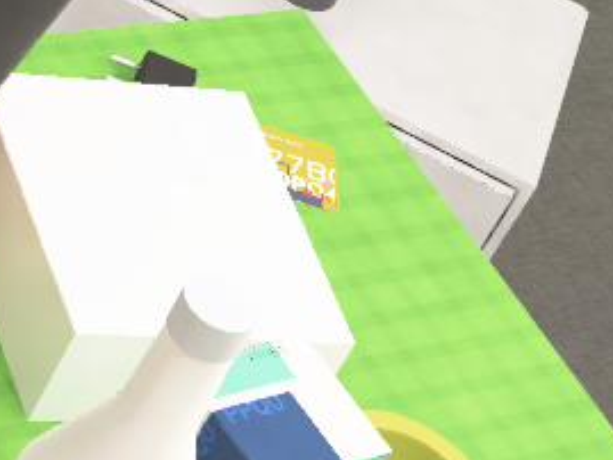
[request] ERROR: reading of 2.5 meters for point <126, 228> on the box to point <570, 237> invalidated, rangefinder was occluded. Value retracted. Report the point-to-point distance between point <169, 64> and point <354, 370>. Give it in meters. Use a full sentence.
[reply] Taking depth into account, point <169, 64> and point <354, 370> are 0.2 m apart.
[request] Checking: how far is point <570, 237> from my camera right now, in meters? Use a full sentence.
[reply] The distance between the lens and point <570, 237> is 3.35 m.
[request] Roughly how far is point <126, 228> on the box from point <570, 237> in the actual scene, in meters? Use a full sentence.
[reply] Going straight from point <126, 228> on the box to point <570, 237> covers 1.79 m.
